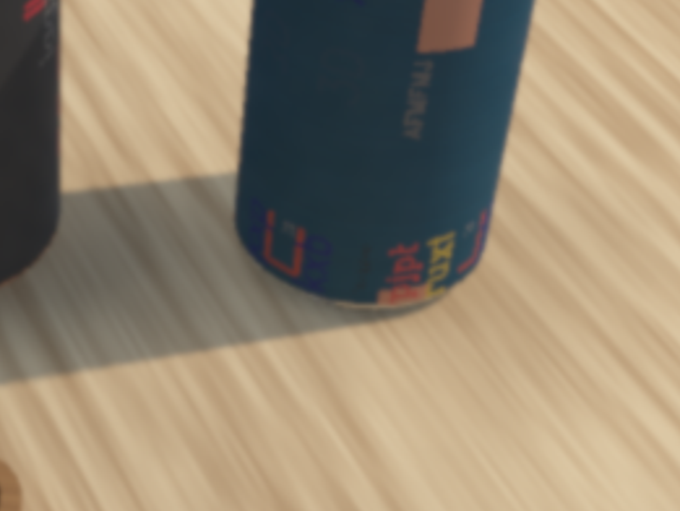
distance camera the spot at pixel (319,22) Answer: Around 42.9 centimeters
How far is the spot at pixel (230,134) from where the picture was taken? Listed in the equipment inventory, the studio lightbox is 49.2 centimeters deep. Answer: Around 53.5 centimeters
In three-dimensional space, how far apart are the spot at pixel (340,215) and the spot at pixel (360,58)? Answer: Around 4.5 centimeters
